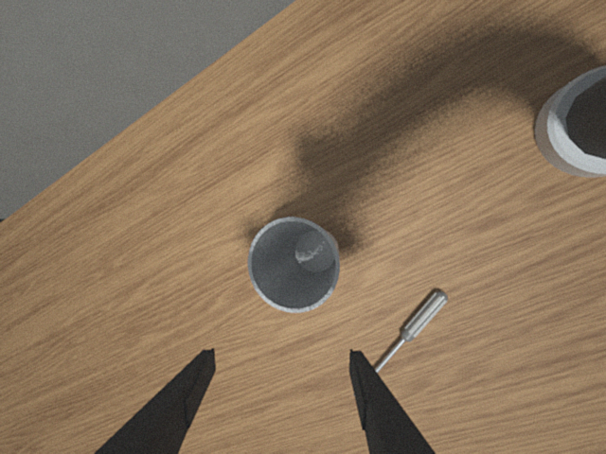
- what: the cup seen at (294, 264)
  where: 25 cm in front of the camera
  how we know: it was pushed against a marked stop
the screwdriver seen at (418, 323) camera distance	23 cm
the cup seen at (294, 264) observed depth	25 cm
